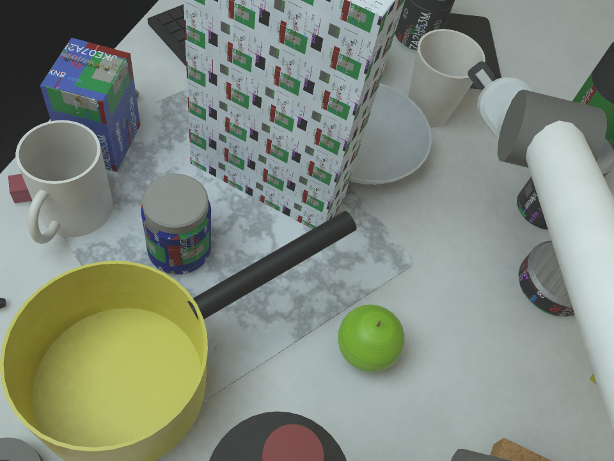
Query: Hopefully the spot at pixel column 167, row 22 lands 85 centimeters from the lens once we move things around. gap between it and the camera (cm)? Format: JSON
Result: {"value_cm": 87.9}
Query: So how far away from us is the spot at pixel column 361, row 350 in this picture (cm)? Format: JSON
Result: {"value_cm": 62.5}
